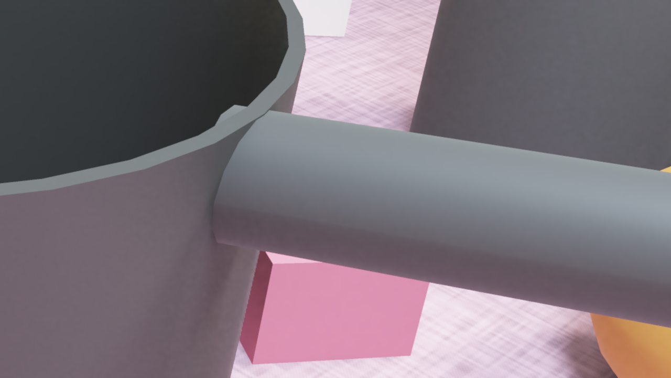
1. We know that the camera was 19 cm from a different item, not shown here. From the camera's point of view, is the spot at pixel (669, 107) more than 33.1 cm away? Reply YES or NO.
YES
